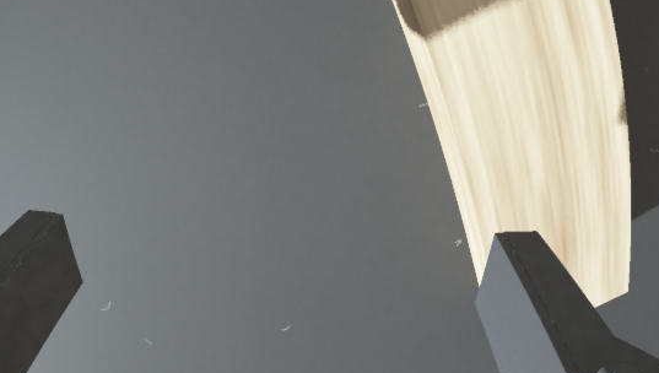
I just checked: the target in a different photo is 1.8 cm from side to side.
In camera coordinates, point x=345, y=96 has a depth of 15.2 cm.
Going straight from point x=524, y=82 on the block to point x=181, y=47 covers 11.1 cm.
